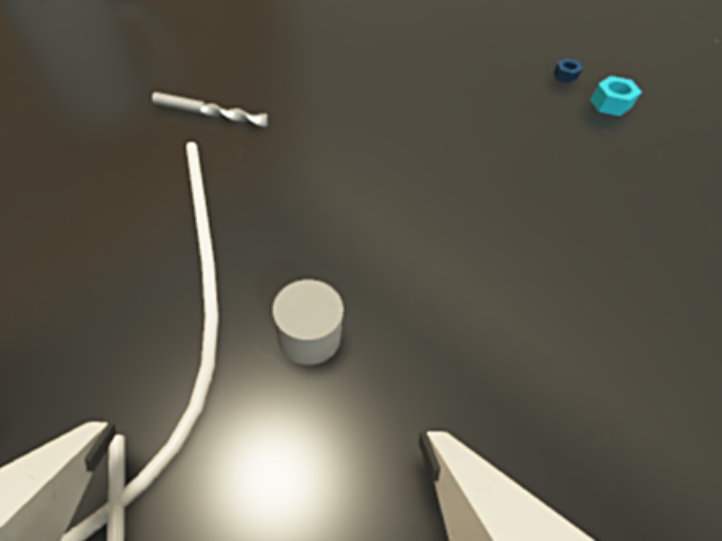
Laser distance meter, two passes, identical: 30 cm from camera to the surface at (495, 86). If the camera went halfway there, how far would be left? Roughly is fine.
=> 15 cm
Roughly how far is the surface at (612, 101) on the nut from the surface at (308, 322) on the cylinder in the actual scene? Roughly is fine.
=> 23 cm
